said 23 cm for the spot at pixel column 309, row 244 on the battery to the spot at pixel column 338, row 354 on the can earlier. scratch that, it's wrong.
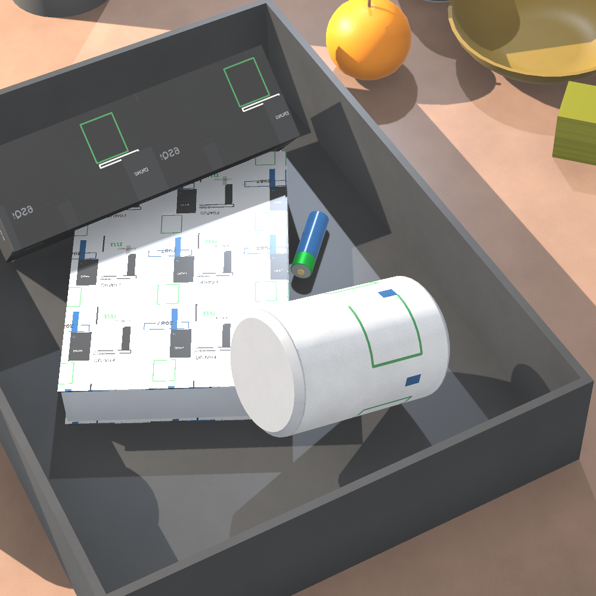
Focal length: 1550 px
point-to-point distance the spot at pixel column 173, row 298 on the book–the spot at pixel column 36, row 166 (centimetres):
12
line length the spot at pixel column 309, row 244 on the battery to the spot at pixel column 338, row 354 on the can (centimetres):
18
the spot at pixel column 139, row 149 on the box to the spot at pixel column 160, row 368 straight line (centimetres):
16
